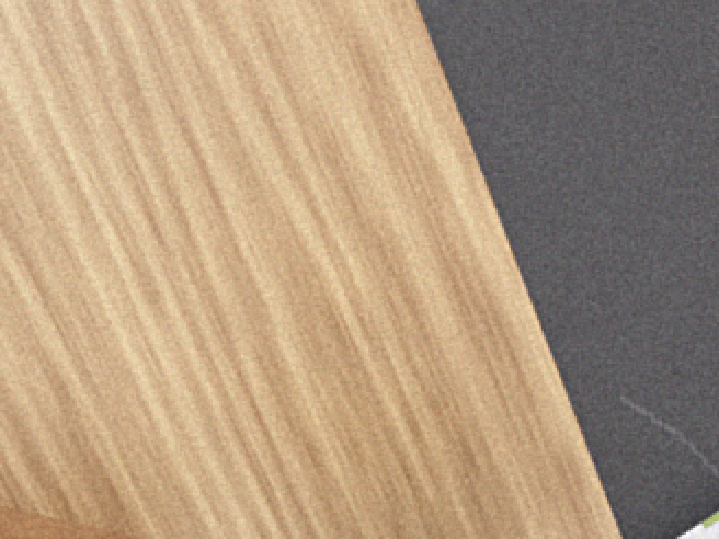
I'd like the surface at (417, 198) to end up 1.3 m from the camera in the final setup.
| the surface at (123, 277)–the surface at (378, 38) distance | 0.054 m. |
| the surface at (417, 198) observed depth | 0.133 m. |
